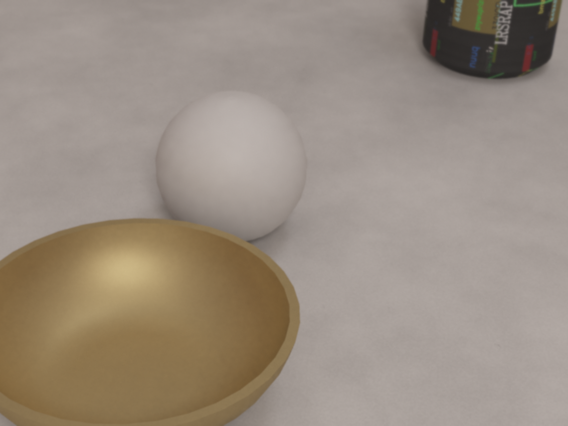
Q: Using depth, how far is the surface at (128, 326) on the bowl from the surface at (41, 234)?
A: approx. 3in
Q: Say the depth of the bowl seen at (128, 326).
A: approx. 13in
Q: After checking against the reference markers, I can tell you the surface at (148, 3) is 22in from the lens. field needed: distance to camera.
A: 22in
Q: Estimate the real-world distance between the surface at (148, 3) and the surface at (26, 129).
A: approx. 6in
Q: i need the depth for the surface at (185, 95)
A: approx. 18in
